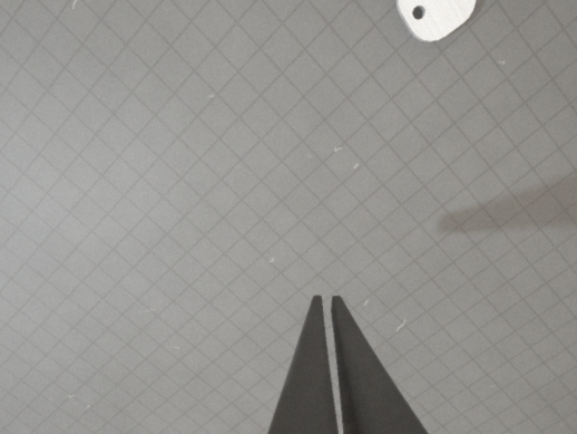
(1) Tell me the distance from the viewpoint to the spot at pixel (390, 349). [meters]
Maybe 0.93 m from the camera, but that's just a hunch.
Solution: About 0.162 m.
